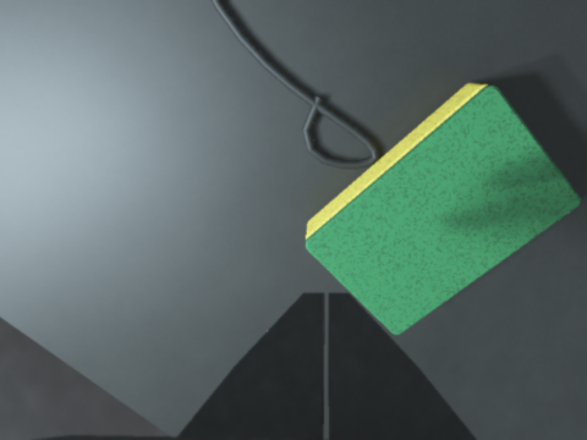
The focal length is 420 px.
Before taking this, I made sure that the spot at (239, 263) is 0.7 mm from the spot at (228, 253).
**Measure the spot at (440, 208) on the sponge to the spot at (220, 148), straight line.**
They're about 9.9 cm apart.

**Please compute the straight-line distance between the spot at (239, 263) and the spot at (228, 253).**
Roughly 0.7 cm. The 0.7 mm figure must have the wrong number or unit.

